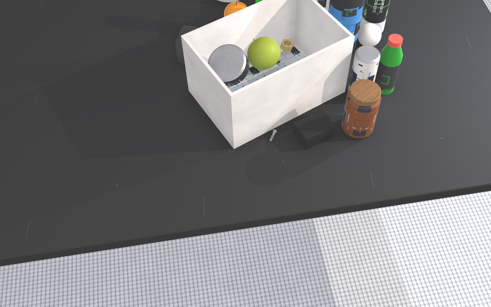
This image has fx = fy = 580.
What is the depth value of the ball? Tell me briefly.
About 1376mm from the camera.
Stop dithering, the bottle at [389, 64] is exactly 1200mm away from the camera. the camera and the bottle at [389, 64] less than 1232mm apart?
yep
